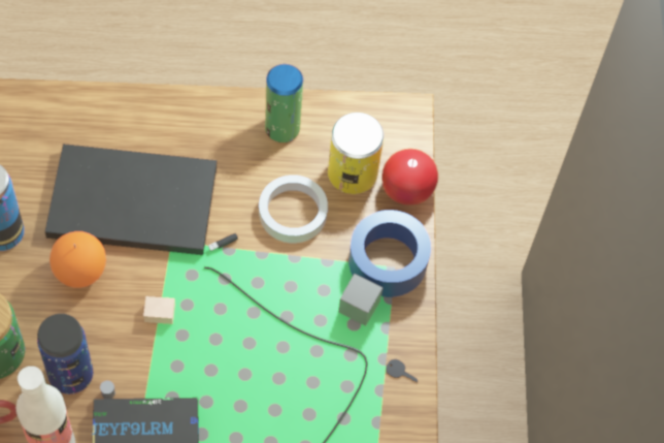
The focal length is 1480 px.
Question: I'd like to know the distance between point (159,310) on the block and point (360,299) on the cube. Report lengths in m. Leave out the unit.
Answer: 0.28

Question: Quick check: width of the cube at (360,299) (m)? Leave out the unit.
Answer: 0.05

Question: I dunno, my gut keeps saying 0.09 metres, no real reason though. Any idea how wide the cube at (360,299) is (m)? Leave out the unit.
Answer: 0.05

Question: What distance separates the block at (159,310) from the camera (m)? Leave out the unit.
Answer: 2.06

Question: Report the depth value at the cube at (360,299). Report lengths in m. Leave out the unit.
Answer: 2.04

